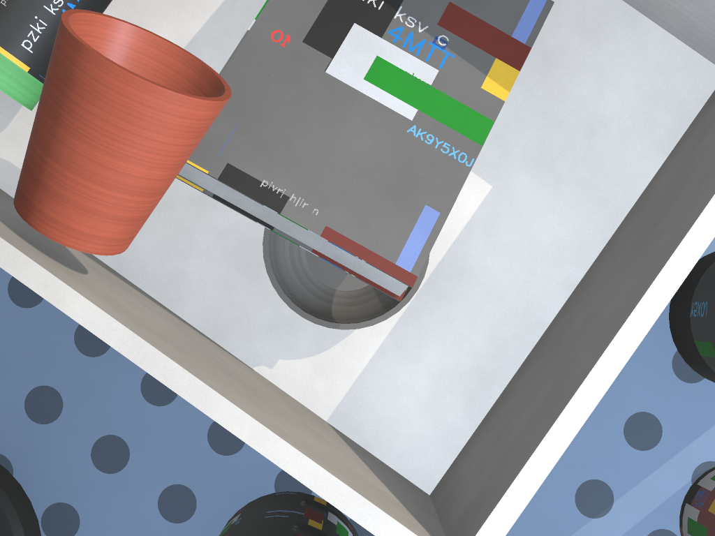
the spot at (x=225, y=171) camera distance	51.7 cm
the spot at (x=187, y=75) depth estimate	50.9 cm
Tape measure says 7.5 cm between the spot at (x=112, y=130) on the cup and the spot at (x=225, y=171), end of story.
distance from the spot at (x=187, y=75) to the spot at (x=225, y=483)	22.8 cm
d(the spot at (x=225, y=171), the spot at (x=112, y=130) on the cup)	7.5 cm
